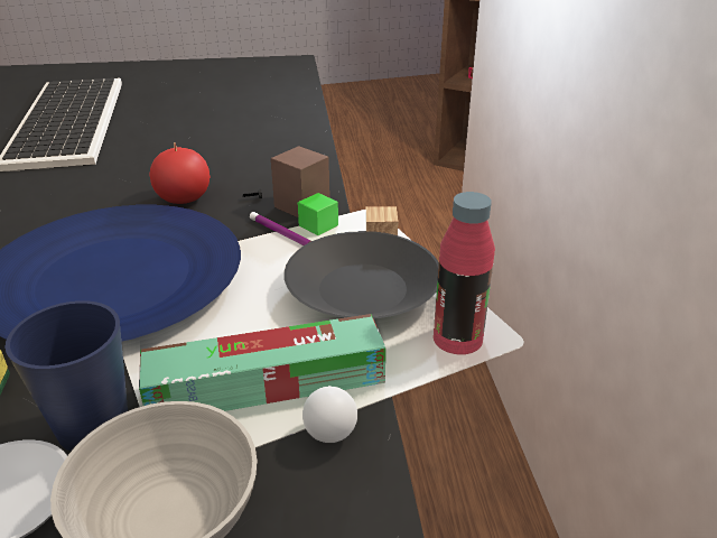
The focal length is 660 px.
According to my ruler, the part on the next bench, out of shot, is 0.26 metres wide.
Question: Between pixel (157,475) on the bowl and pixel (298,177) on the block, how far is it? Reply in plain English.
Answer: About 0.396 metres.

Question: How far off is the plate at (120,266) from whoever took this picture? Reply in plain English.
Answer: Around 0.703 metres.

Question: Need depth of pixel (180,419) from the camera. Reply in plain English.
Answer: I'd estimate 0.478 metres.

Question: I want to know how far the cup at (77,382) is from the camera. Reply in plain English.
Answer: Looks like 0.452 metres.

